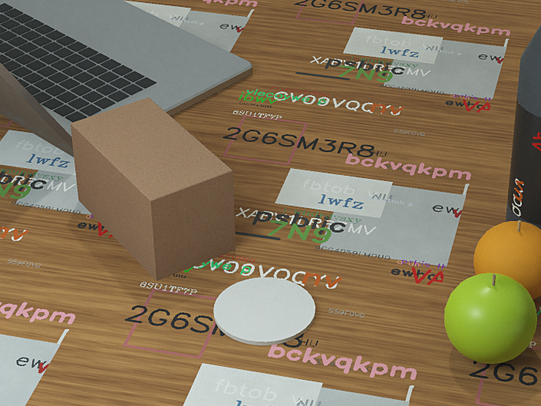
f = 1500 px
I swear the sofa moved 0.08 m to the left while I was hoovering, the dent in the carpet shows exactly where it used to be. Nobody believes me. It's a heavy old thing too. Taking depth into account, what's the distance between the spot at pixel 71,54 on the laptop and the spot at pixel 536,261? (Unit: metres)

Straight-line distance, the spot at pixel 71,54 on the laptop to the spot at pixel 536,261: 0.62 m.

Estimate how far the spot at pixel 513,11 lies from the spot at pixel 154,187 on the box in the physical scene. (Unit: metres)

Taking depth into account, the spot at pixel 154,187 on the box and the spot at pixel 513,11 are 0.62 m apart.

